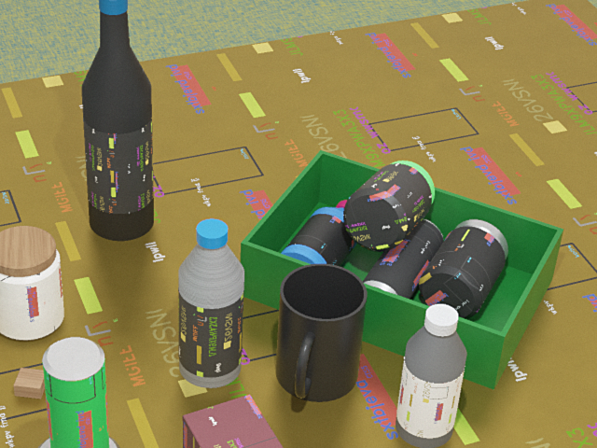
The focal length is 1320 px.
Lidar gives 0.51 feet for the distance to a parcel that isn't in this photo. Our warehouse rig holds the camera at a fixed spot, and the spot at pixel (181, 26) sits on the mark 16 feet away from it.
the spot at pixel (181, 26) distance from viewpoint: 16 feet
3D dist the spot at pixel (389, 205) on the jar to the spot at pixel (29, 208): 2 feet
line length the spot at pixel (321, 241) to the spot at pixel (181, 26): 10 feet
